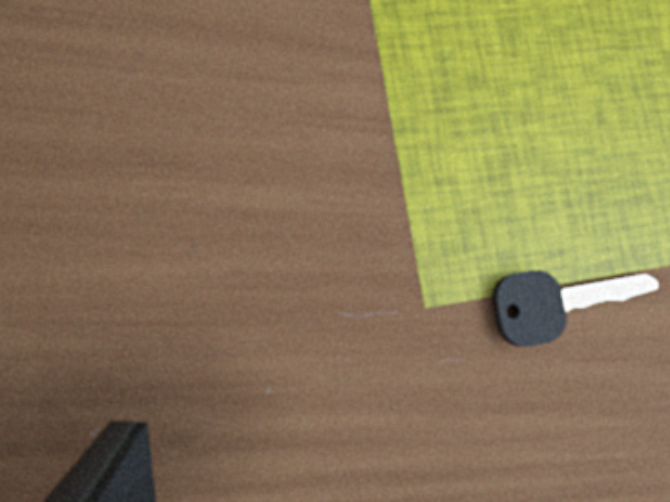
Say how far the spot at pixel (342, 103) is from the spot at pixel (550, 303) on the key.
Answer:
Around 7.6 cm.
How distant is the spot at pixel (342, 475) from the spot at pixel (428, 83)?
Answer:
Around 10.3 cm.
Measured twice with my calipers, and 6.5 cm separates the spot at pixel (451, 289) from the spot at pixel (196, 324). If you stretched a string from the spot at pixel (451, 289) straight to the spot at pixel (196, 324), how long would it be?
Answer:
6.5 cm.
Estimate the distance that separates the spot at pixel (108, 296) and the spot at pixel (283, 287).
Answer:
Around 4 cm.
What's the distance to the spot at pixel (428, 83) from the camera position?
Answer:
Around 17.6 cm.
